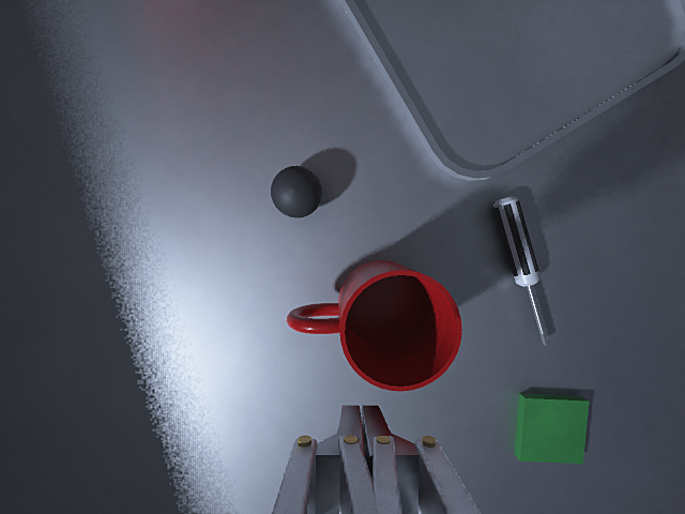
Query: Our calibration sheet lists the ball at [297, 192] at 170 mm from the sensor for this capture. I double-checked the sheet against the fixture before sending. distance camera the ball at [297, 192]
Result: 170 mm
